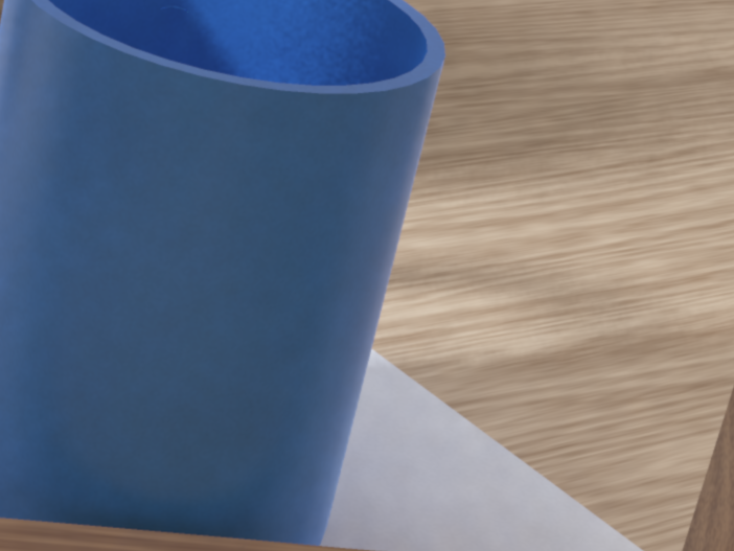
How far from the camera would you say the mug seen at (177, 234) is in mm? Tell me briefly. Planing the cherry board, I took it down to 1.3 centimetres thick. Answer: Measured from the camera, the mug seen at (177, 234) is 418 millimeters away.
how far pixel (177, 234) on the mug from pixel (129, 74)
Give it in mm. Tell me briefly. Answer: Straight-line distance, pixel (177, 234) on the mug to pixel (129, 74): 26 millimeters.
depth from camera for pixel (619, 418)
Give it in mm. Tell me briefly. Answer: The range from the camera to pixel (619, 418) is 545 millimeters.
